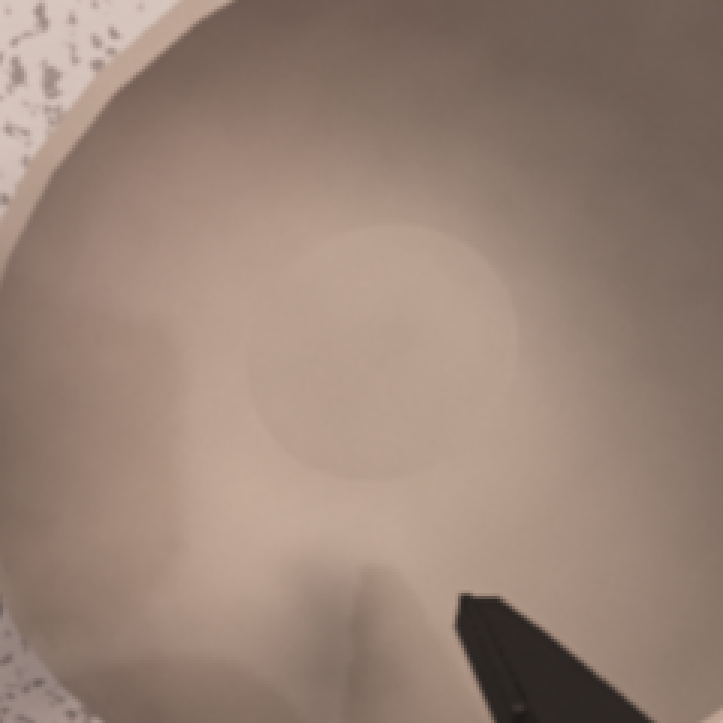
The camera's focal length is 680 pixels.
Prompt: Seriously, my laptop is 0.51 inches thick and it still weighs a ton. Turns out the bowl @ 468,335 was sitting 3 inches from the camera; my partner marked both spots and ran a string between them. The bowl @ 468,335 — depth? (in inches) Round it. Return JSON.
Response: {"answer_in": 3}

